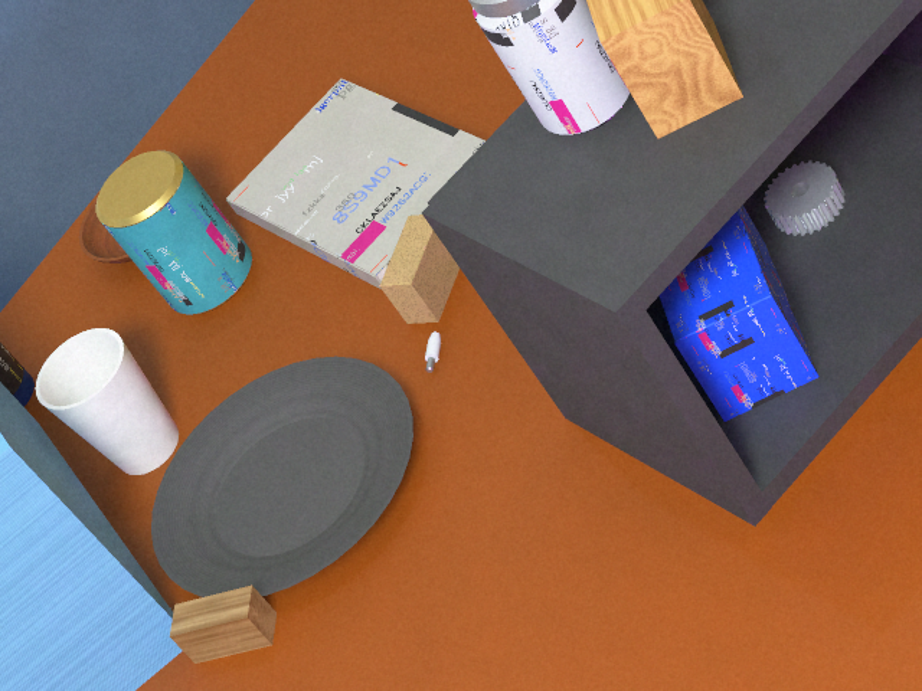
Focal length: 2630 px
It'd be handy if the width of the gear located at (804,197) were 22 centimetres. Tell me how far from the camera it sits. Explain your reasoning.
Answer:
Physical span: about 4.9 cm
Opposite edges: (771, 216), (838, 180)
Apparent span = sqrt((838 - 771)^2 + (216 - 180)^2) = 76 px
Depth = focal length * physical span / apparent span = 2630 * 4.9 / 76 = 169.6 cm
